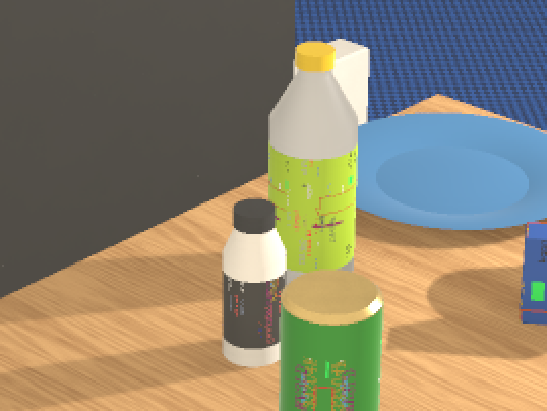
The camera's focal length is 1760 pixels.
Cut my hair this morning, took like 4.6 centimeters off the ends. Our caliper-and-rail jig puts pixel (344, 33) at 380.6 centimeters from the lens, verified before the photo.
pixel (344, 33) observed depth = 380.6 centimeters
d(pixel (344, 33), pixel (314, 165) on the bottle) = 267.6 centimeters
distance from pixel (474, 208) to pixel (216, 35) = 33.8 centimeters
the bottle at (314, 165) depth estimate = 115.5 centimeters
